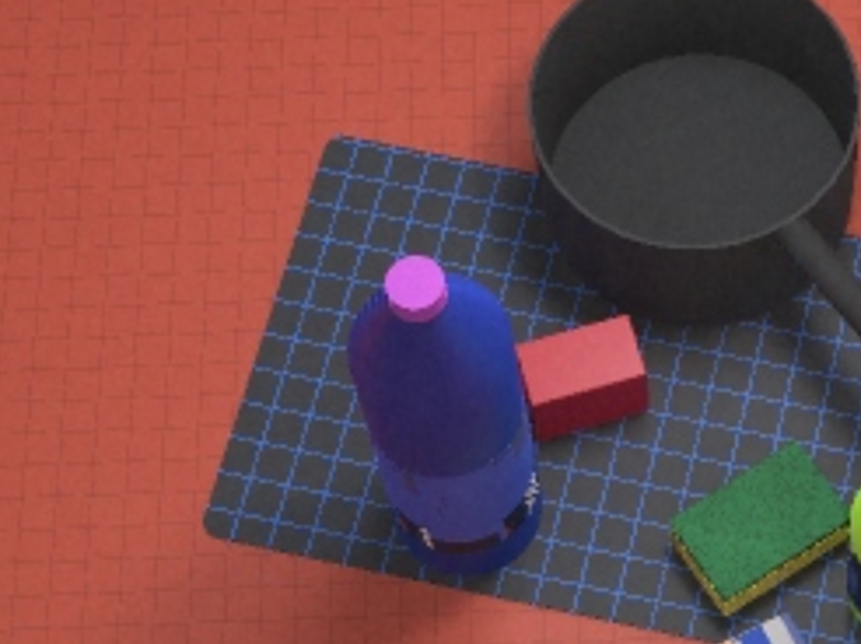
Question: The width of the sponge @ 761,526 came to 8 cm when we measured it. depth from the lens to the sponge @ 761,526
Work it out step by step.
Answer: Real span ≈ 8.0 cm (given)
Edge pixels: (732, 483), (790, 571)
Span in pixels = √((790 − 732)² + (571 − 483)²) = 105 px
Focal length ≈ 3070 px
Distance = focal length × real span / span in pixels = 3070 × 8.0 / 105 = 233.9 cm
